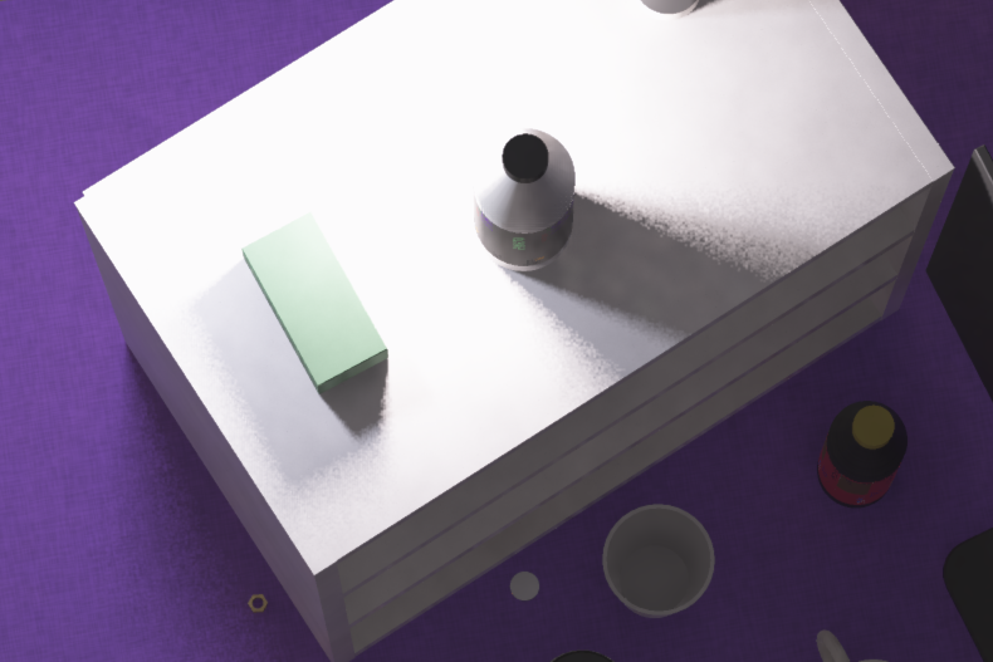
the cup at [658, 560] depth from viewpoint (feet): 11.6
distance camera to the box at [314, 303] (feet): 10.2
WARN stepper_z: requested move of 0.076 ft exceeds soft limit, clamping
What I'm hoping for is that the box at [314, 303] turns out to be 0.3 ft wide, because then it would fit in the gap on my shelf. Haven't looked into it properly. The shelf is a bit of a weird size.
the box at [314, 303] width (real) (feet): 0.2
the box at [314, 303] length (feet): 0.4
